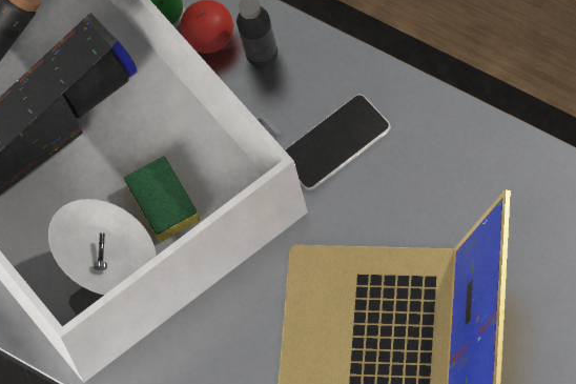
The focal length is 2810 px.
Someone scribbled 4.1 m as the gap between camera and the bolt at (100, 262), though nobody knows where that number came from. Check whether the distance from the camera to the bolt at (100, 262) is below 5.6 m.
Yes
